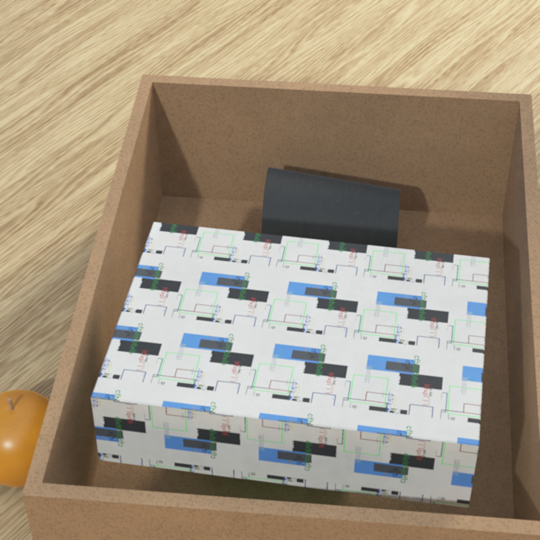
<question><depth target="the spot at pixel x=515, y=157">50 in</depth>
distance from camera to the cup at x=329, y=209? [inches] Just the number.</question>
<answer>49.5</answer>
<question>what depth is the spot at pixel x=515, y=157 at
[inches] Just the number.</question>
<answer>50</answer>
